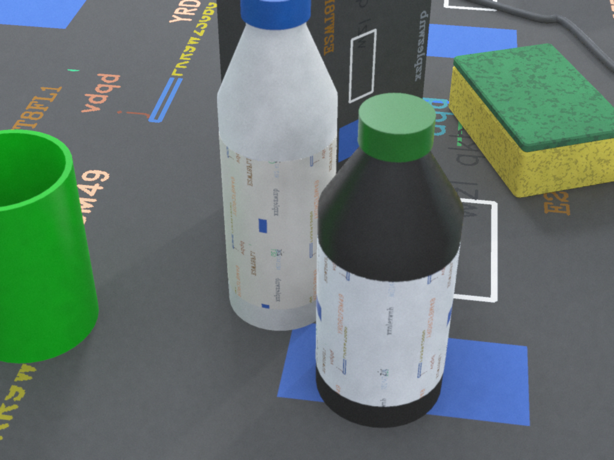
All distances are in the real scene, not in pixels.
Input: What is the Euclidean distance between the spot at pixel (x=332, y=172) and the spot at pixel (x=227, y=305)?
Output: 10.2 cm.
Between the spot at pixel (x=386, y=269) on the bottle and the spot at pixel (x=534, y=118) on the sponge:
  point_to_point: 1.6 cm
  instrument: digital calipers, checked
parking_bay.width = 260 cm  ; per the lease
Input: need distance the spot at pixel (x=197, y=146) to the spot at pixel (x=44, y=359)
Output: 19.9 cm.
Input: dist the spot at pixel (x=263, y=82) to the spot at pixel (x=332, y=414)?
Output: 15.7 cm.
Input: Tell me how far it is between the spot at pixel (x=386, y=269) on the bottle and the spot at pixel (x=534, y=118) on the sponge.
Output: That 1.6 cm doesn't fit this picture. I'd estimate 23.5 cm.
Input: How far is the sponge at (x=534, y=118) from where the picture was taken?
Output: 58.8 cm.
